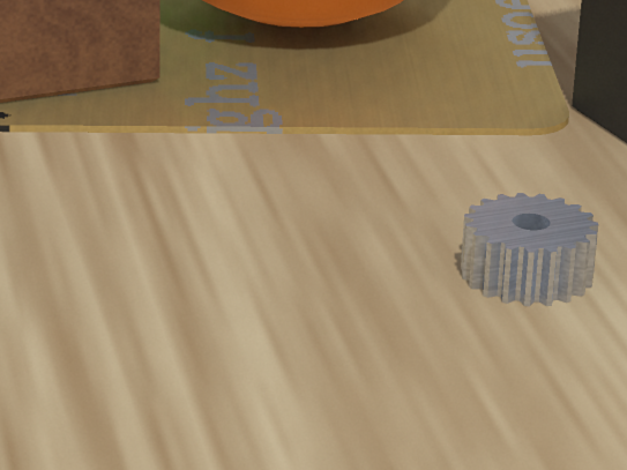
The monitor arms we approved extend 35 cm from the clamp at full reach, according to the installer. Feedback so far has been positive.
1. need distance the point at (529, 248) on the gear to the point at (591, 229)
Approx. 1.6 cm.
